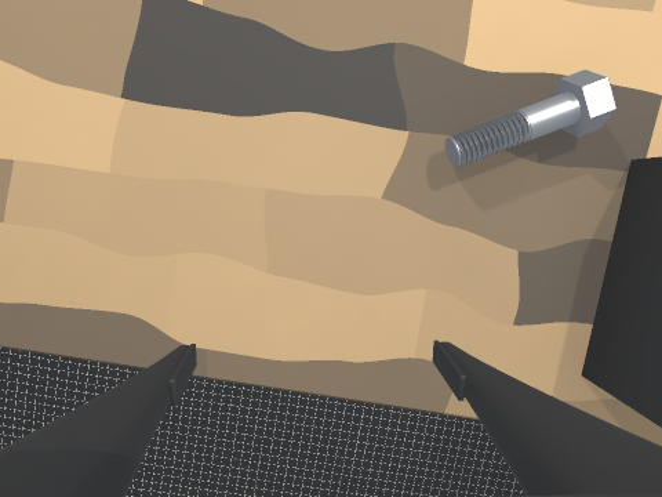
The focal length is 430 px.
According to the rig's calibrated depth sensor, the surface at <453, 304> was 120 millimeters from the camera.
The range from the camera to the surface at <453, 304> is 120 millimeters.
